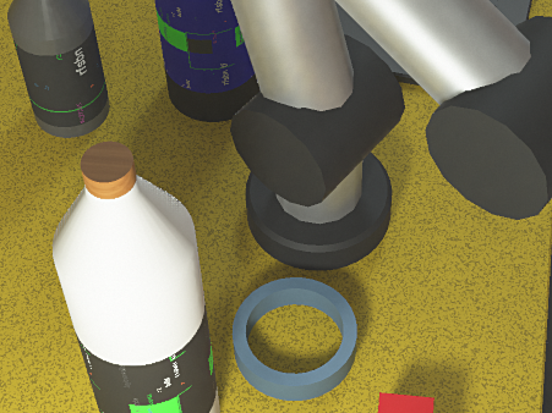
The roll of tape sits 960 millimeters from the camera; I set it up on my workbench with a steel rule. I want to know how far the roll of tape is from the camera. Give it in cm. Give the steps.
Distance from the camera ≈ 96.0 cm, as given
Answer: 96.0 cm
